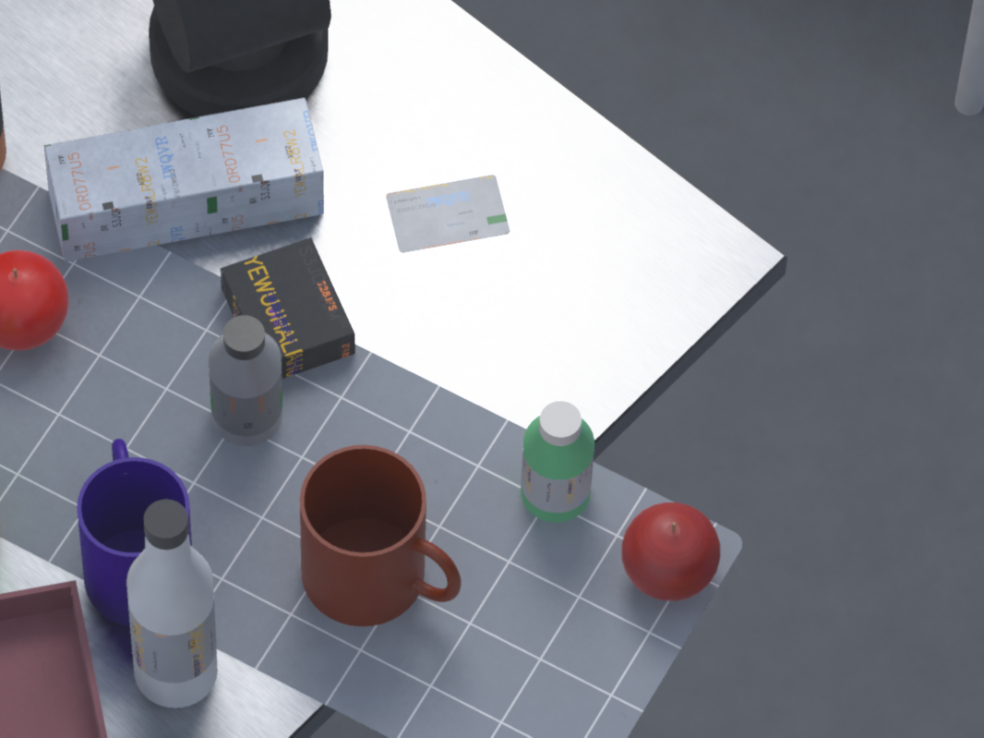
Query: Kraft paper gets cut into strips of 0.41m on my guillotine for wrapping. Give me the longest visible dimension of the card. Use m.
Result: 0.08m.
